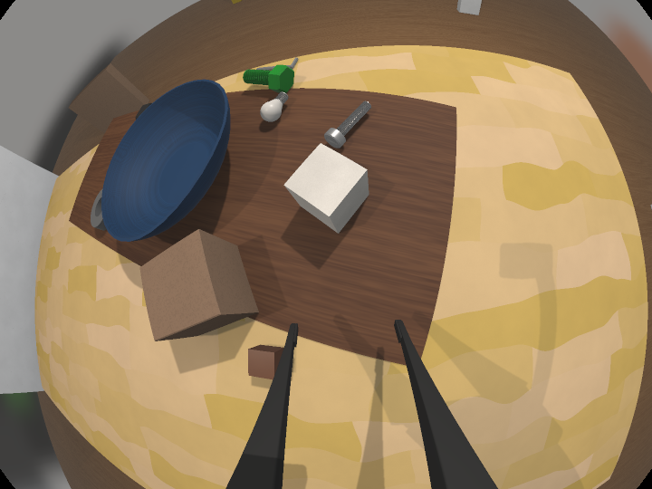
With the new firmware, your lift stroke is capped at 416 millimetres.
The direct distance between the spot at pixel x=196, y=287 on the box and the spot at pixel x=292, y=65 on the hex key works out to 282 millimetres.
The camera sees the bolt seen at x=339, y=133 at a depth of 200 millimetres.
